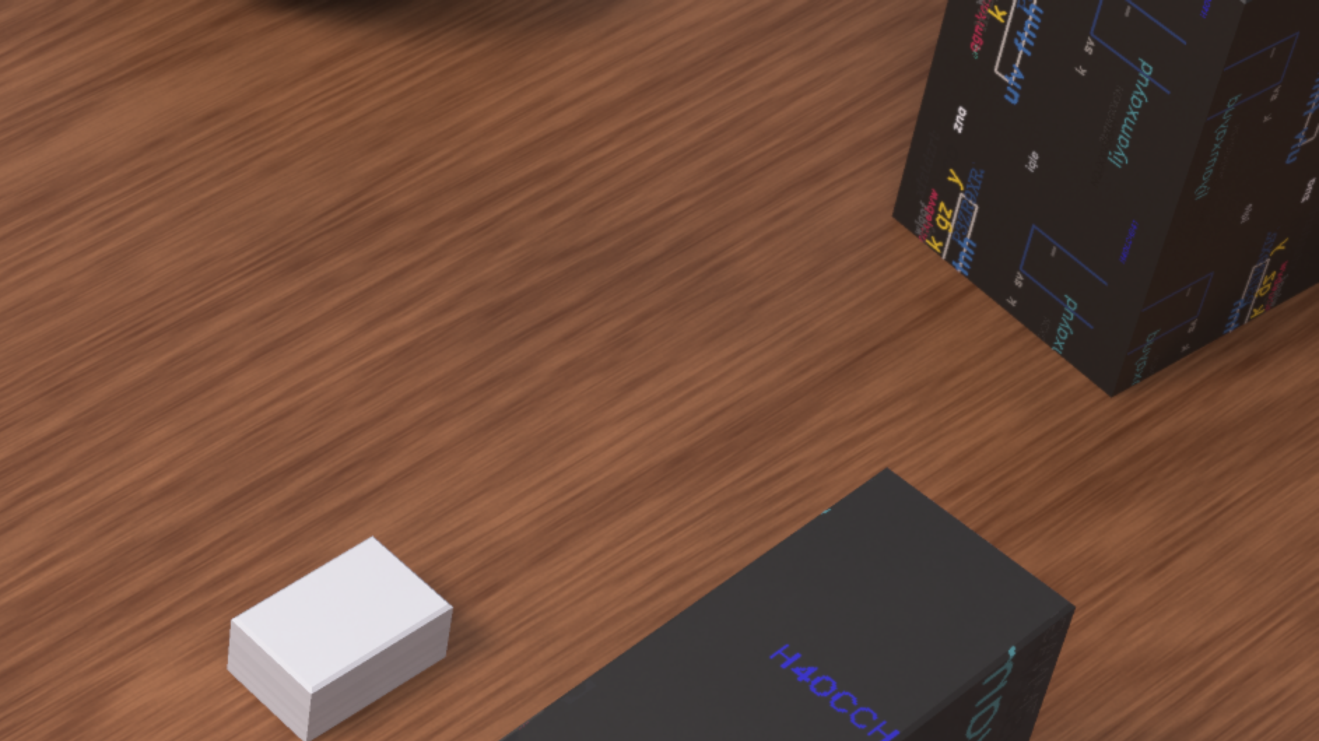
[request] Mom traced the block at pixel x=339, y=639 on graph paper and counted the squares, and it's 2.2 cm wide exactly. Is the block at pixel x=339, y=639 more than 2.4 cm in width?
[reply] no
